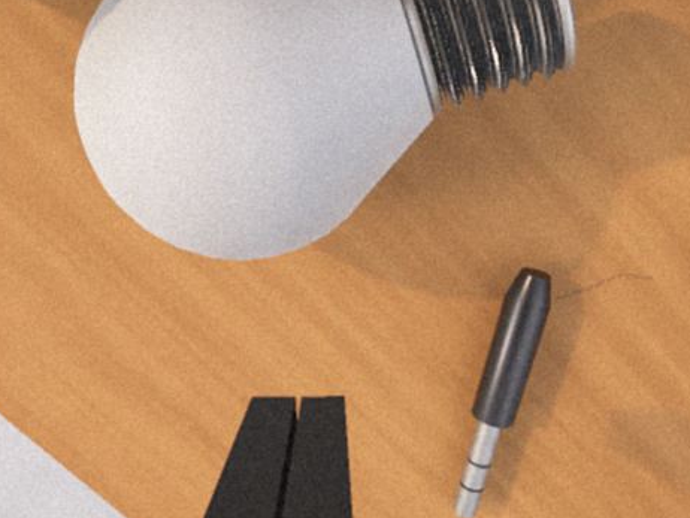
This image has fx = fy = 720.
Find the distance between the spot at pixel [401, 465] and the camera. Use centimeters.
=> 18.9 centimetres
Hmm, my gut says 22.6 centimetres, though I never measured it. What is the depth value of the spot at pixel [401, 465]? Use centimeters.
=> 18.9 centimetres
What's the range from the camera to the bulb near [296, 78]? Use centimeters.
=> 10.8 centimetres
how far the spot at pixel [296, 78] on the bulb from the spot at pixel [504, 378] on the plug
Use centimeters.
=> 9.3 centimetres
